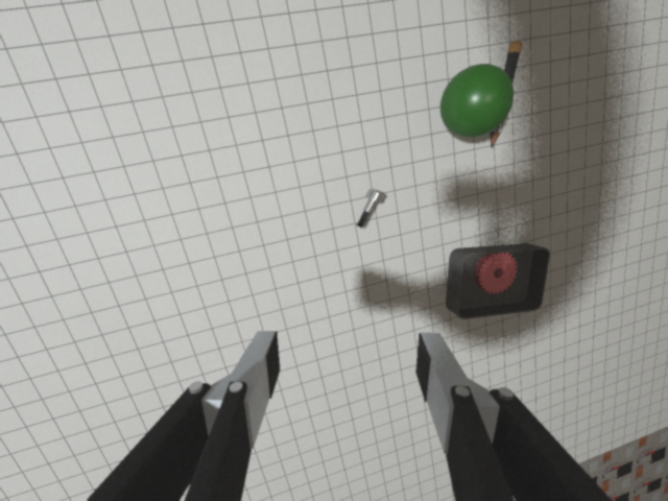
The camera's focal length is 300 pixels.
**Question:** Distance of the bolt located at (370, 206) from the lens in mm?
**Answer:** 275

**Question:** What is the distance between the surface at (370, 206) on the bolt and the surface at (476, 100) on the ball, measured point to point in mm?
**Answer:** 116

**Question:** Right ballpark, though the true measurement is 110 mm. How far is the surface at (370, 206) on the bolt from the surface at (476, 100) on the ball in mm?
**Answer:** 110

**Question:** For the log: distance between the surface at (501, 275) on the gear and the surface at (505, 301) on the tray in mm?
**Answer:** 38

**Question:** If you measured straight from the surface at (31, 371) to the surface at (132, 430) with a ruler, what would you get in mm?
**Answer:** 96

